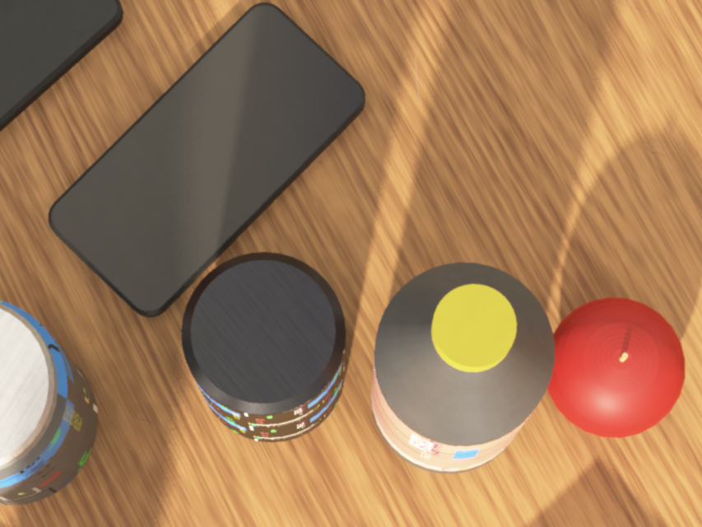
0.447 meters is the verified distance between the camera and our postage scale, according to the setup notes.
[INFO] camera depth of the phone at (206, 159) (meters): 1.037
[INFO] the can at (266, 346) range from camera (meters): 0.908
